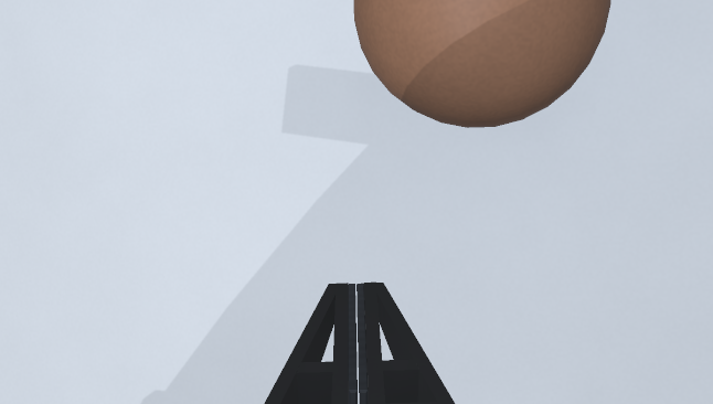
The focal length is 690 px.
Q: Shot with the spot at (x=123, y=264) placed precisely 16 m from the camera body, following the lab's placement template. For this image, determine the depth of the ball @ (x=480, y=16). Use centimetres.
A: 9.8 cm.
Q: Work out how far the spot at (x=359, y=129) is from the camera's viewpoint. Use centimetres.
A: 14.6 cm.
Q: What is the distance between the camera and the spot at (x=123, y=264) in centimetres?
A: It looks closer to 16 cm, so I'd double-check that 16 m.
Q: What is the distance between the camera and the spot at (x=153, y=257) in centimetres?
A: 15.8 cm.
